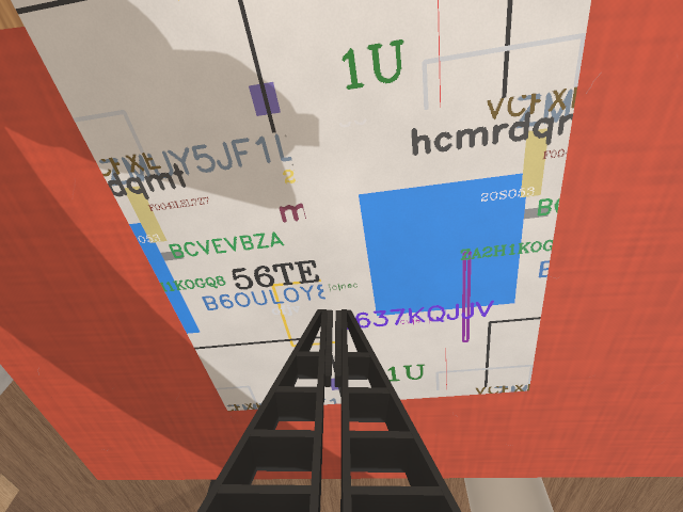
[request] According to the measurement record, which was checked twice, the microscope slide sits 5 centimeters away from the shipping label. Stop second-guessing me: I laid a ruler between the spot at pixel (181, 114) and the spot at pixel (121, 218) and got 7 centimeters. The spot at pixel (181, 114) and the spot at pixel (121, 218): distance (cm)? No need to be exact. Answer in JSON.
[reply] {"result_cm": 7}
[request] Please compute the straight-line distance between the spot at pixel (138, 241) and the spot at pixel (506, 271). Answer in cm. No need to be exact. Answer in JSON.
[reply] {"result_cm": 20}
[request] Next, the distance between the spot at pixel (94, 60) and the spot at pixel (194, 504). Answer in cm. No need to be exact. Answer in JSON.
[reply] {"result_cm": 281}
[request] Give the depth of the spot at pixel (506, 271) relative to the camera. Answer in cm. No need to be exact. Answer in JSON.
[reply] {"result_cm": 22}
